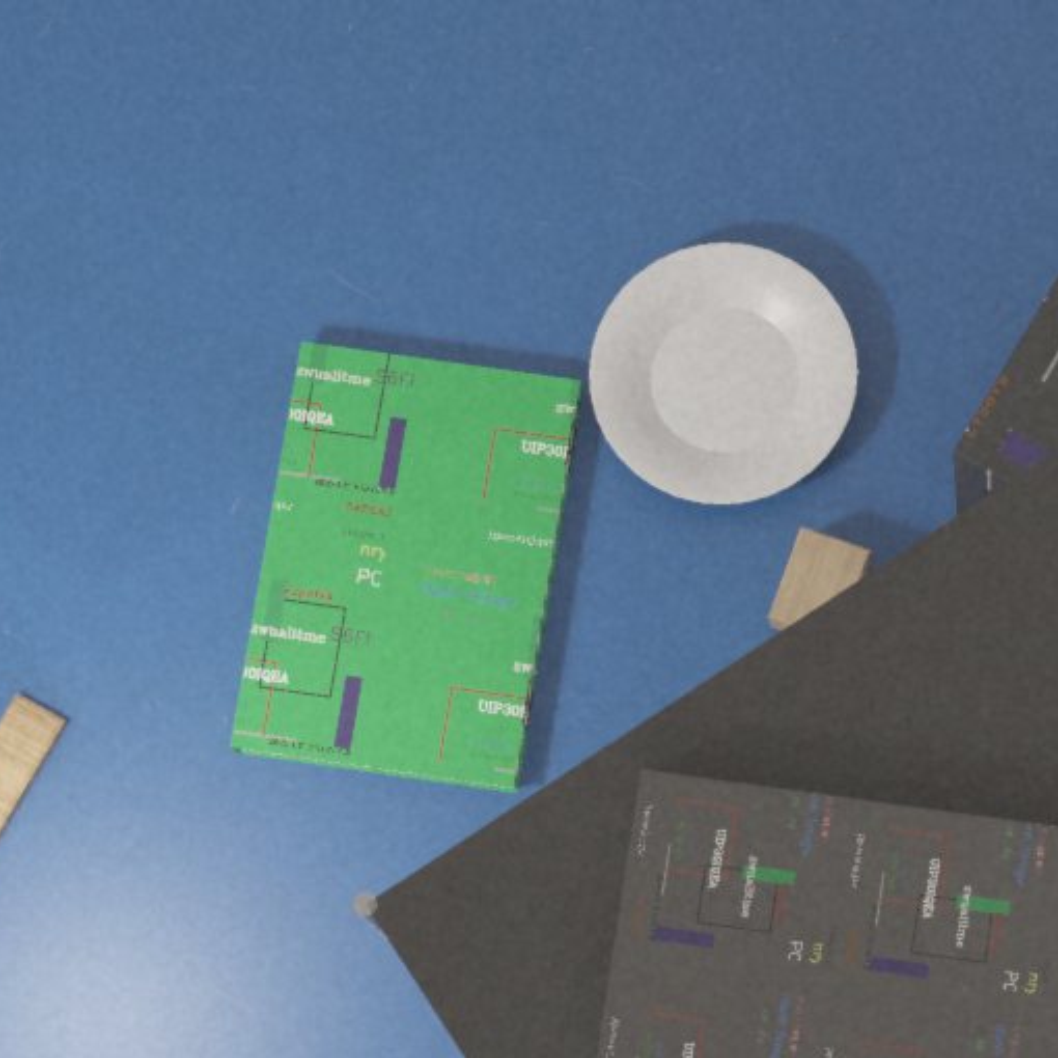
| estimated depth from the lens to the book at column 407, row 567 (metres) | 2.41 |
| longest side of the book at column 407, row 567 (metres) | 0.22 |
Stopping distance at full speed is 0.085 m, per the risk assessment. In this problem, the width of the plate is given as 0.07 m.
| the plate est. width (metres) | 0.07 |
